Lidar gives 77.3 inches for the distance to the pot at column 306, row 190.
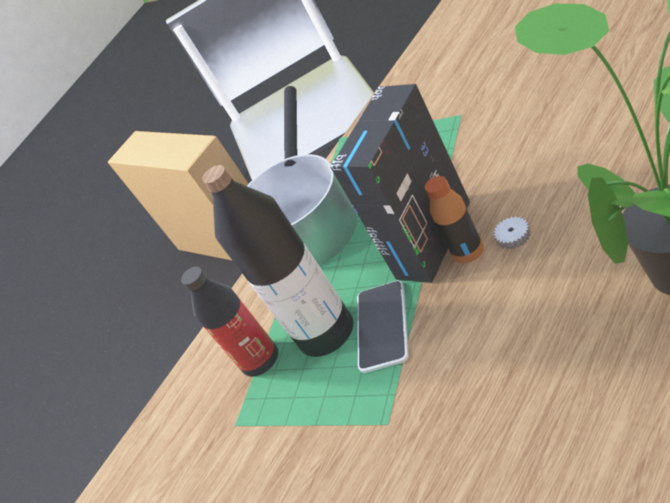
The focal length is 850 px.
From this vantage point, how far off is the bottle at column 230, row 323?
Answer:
approximately 62 inches
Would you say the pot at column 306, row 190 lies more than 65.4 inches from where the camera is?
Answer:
yes
